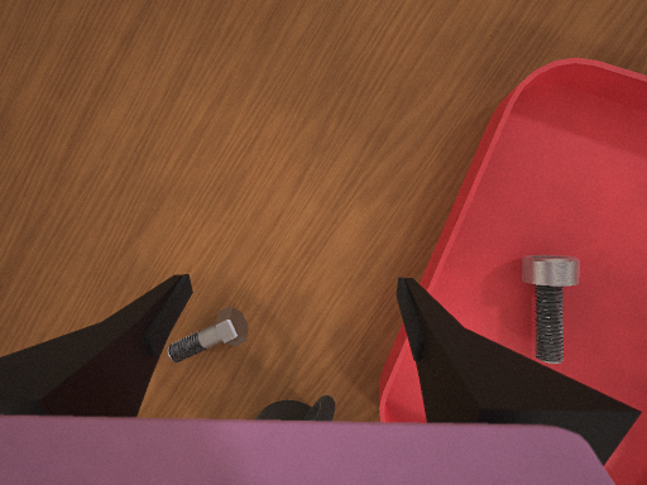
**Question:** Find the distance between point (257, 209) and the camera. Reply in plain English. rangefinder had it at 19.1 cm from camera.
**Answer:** It's 19.1 cm away.

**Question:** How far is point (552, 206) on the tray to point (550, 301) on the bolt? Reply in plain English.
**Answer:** 4.6 cm

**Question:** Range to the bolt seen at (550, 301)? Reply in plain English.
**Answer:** The depth is 15.4 cm.

